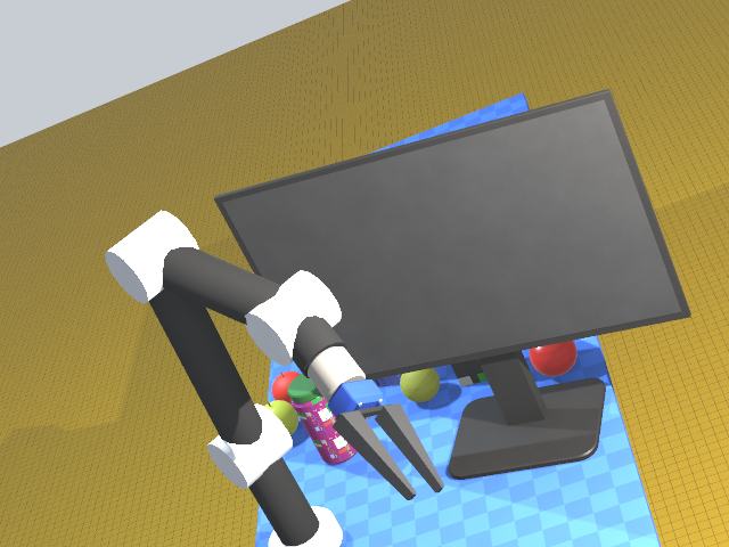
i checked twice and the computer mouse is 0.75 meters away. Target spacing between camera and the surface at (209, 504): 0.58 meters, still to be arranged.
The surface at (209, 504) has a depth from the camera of 3.5 meters.
